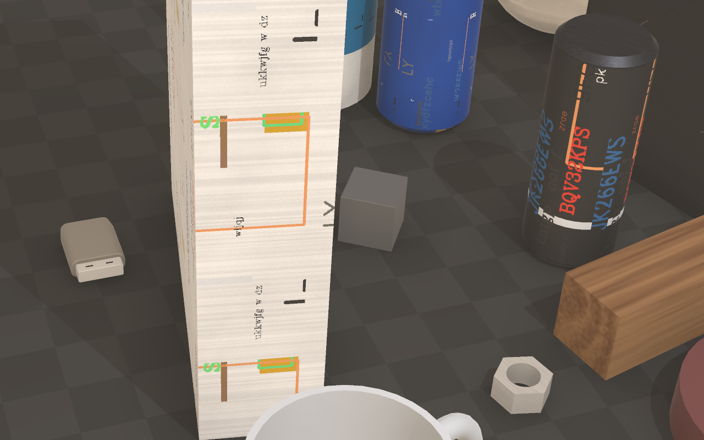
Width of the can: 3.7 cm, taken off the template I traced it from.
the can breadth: 3.7 cm.
